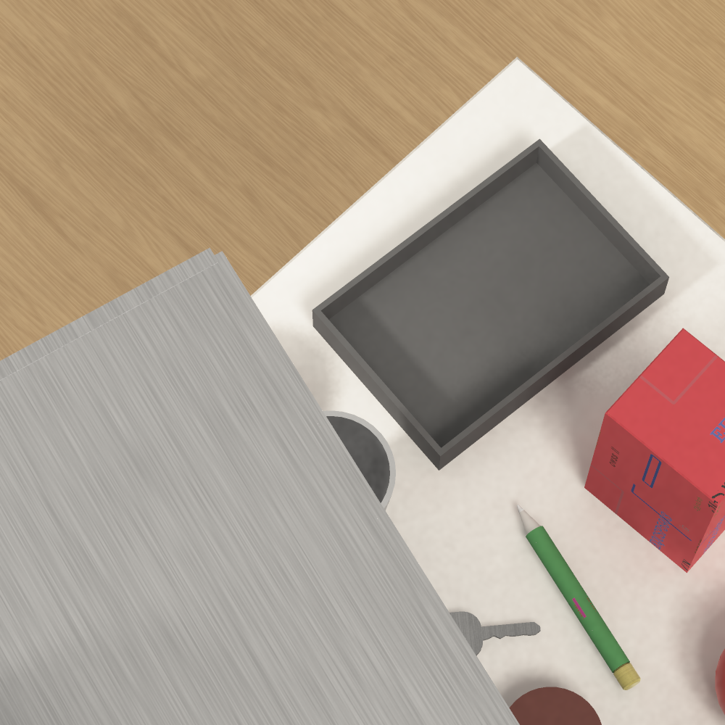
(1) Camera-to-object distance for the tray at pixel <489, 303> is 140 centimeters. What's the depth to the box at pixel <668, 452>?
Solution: 123.7 centimeters
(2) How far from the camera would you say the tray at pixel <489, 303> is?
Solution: 140 centimeters
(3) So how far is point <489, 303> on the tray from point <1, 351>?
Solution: 109.3 centimeters
